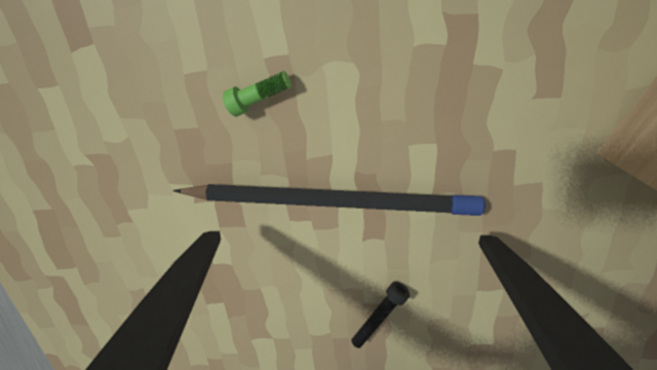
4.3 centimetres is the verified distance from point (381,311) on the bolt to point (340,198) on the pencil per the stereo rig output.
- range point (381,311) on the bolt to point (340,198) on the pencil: 4.3 centimetres.
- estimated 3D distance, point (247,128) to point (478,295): 8.9 centimetres.
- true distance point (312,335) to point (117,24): 11.3 centimetres.
